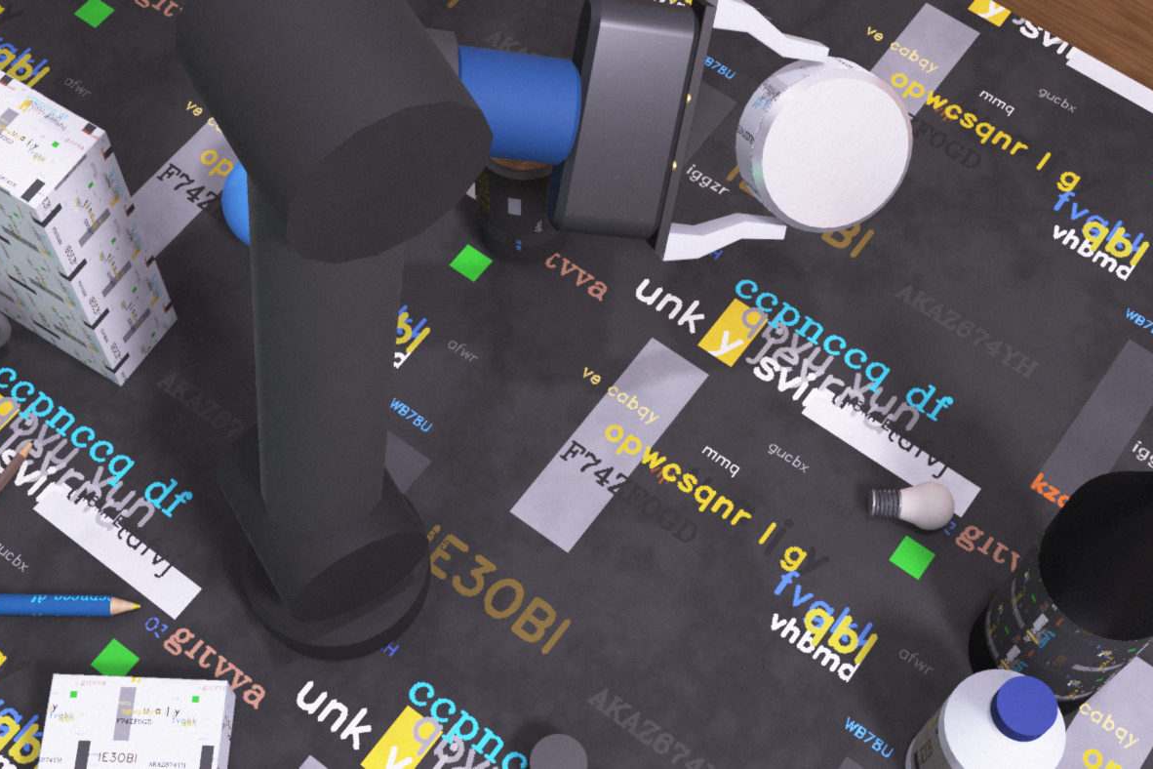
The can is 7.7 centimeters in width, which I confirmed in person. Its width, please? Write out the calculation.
Actual size: about 7.7 cm (your figure)
Answer: 7.7 cm
